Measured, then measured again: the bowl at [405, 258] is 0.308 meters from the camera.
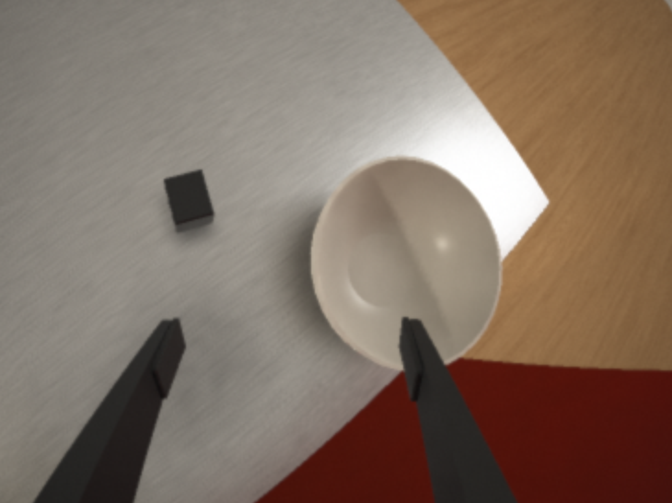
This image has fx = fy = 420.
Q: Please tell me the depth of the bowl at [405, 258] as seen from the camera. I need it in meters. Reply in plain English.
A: It's 0.308 meters.
